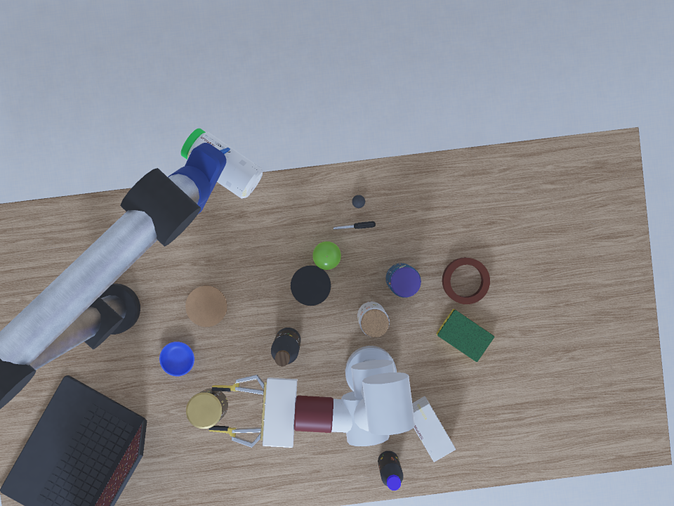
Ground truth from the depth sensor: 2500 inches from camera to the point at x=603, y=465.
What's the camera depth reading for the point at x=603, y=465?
Roughly 69.3 inches. The 2500 inches figure must have the wrong number or unit.
